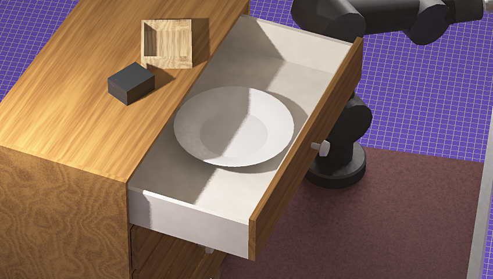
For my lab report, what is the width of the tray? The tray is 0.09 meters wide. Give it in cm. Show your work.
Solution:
Real size = 9.0 cm, as given
So the width is 9.0 cm.
